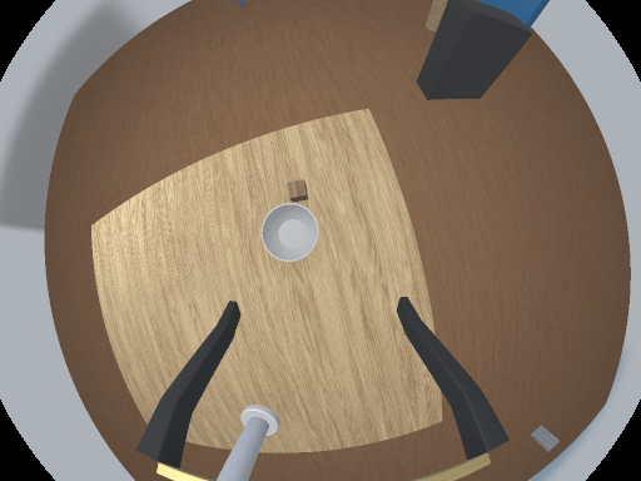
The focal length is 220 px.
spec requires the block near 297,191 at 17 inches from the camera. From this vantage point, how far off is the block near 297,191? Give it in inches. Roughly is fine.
15
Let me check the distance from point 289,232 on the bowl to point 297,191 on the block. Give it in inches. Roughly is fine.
3
